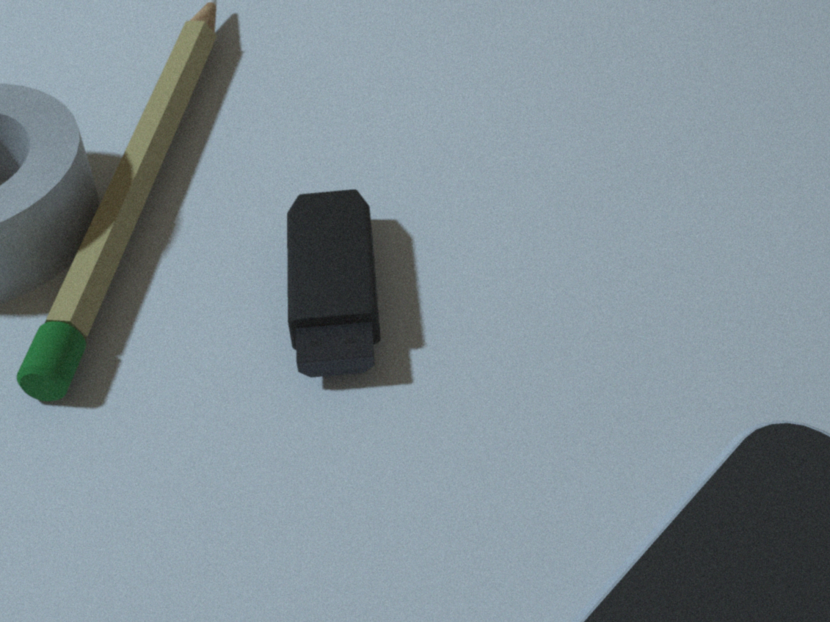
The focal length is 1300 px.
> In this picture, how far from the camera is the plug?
244 mm
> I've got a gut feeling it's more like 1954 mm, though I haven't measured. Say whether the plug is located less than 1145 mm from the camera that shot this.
yes
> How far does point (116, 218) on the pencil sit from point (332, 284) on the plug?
50 mm
